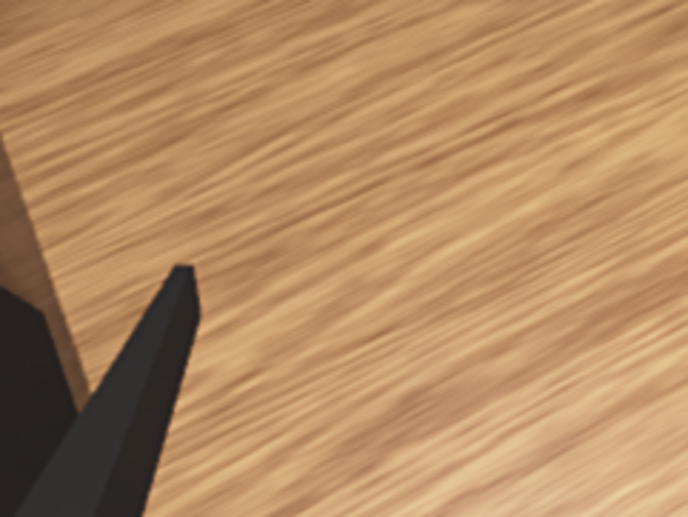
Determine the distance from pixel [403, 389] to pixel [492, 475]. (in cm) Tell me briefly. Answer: Roughly 6.5 centimeters.
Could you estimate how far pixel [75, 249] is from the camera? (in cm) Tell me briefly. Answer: 50.8 centimeters or so.
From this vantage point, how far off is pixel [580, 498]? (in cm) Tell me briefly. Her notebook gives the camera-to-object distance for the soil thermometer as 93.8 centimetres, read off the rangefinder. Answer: 43.4 centimeters, roughly.
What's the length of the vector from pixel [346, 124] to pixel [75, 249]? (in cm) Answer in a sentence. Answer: I'd say 17.9 centimeters.
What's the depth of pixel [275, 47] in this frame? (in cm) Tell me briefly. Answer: Looks like 54.2 centimeters.
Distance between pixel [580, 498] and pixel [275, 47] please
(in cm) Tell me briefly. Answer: Roughly 33.2 centimeters.
